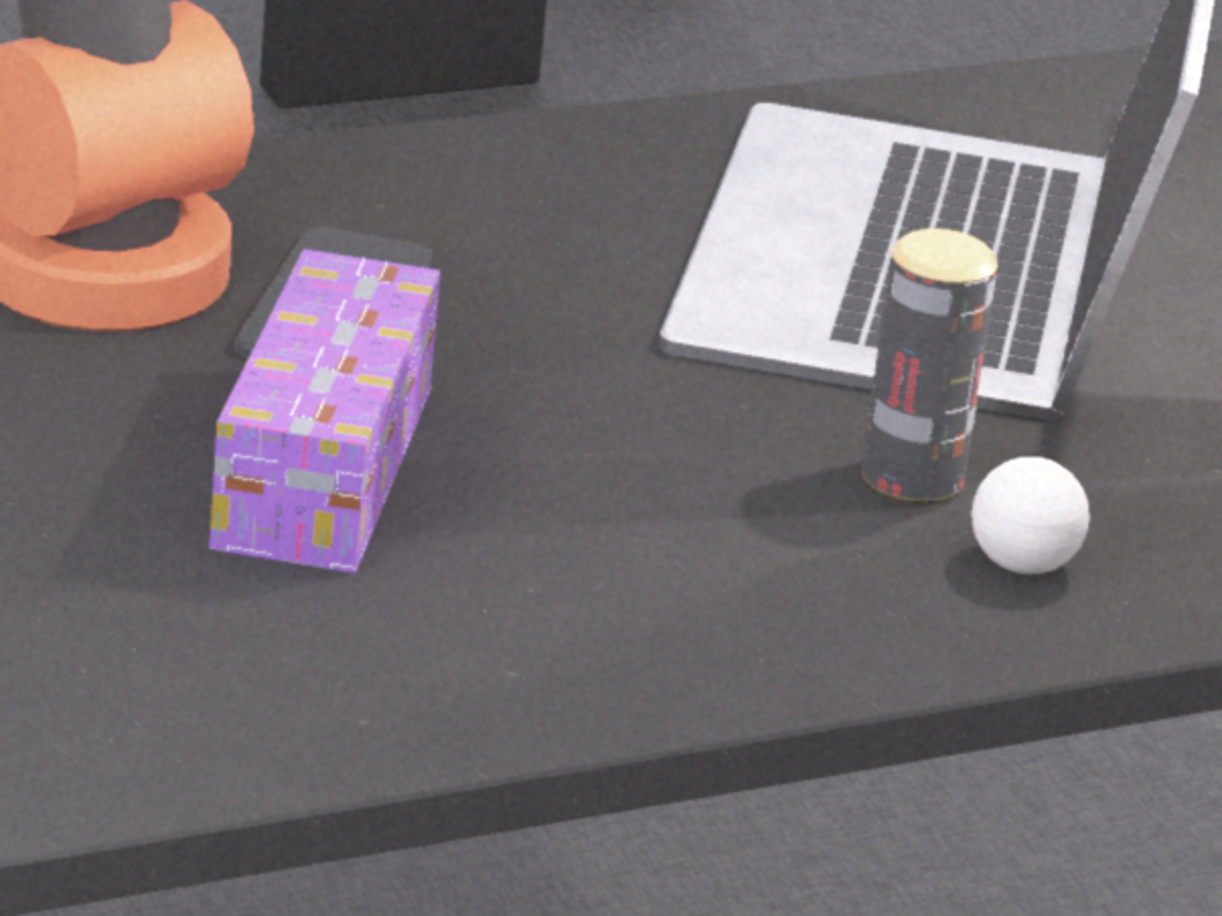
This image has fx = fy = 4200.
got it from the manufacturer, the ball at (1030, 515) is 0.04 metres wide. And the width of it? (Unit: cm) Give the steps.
Real size = 4.0 cm (your figure)
So the width is 4.0 cm.
